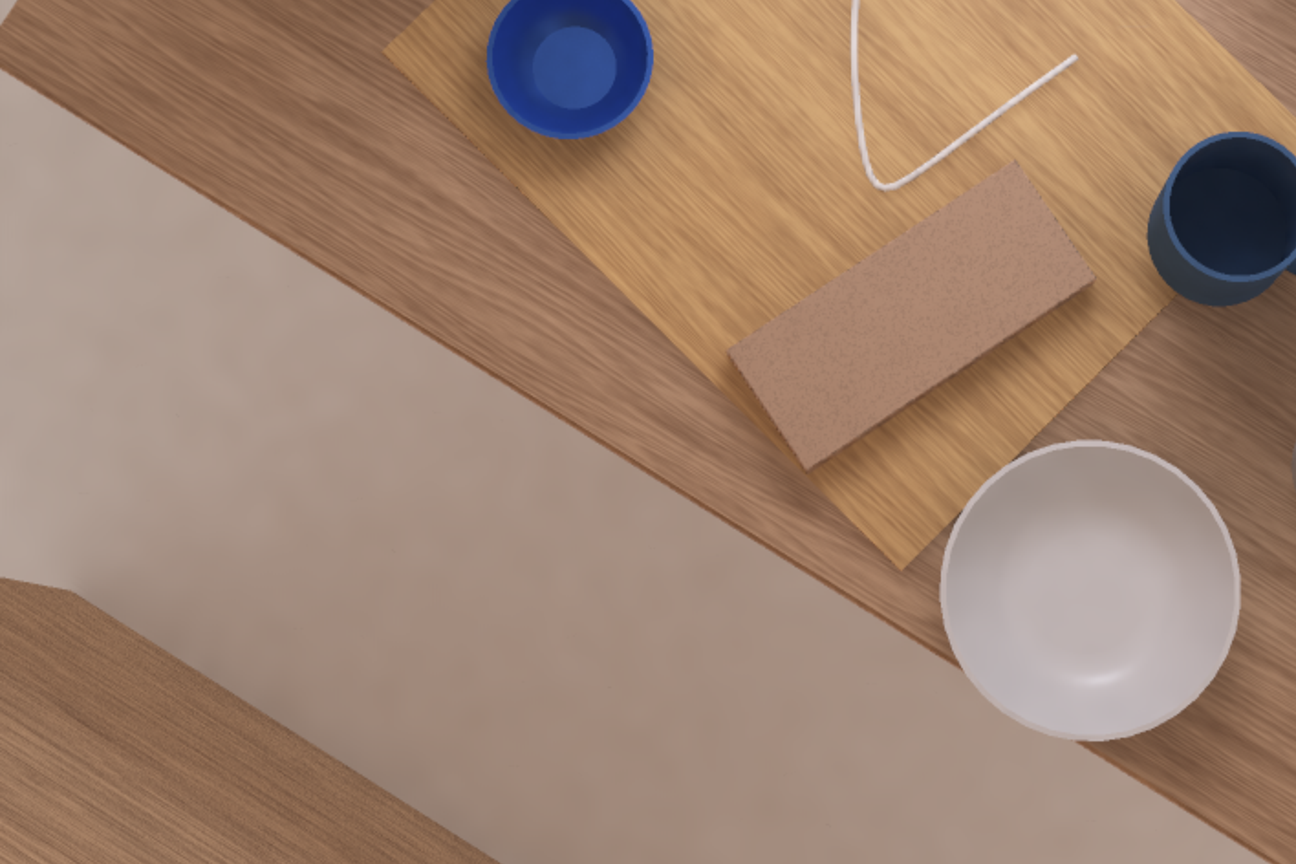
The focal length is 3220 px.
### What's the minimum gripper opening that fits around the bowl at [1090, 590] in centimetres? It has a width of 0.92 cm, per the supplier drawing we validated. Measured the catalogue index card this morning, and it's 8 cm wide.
0.92 cm can't be right. It looks like about 15 cm.

